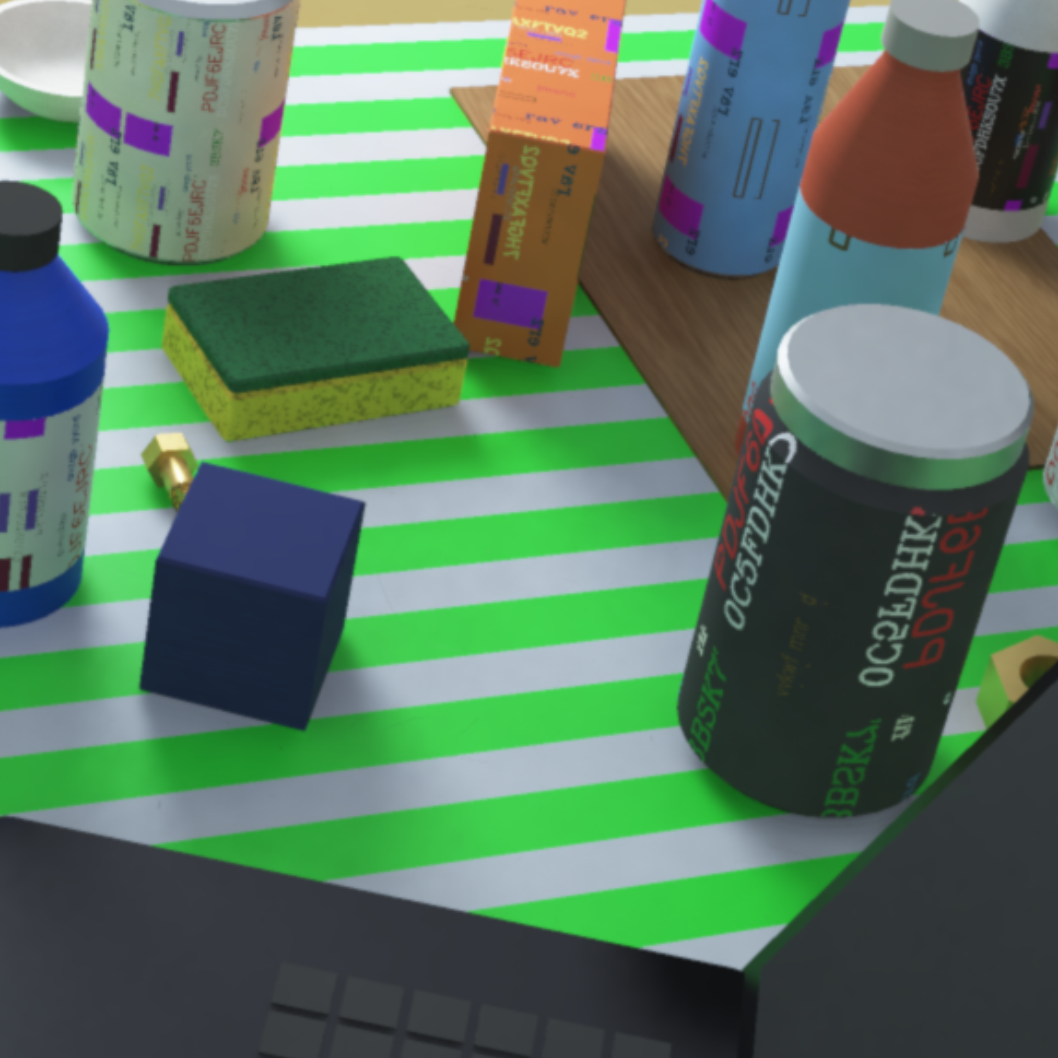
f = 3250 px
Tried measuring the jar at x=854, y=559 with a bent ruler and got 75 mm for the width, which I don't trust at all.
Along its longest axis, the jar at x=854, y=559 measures 159 mm.
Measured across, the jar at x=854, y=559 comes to 81 mm.
